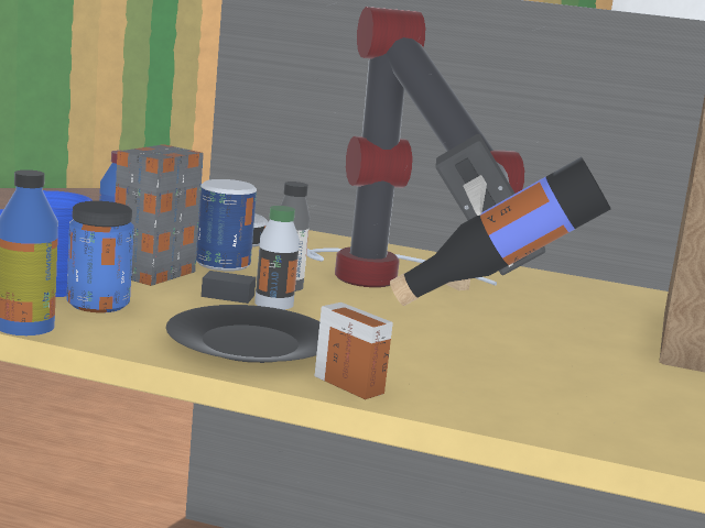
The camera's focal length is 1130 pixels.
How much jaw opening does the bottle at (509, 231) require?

5.7 cm, roughly.

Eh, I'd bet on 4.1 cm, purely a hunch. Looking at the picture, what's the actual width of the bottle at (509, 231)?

Roughly 5.7 cm.

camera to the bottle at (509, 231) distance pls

The depth is 111.3 cm.

